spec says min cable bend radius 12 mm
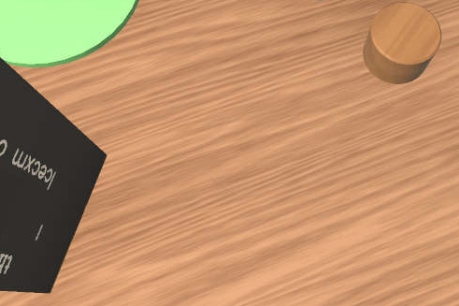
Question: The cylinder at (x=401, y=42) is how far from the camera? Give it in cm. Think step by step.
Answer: True size ≈ 3.0 cm
Edges: (370, 27), (431, 58)
Size in pixels = √((431 - 370)² + (58 - 27)²) = 68 px
Focal length ≈ 520 px
Depth = focal length · true size / size in pixels = 520 · 3.0 / 68 = 22.9 cm
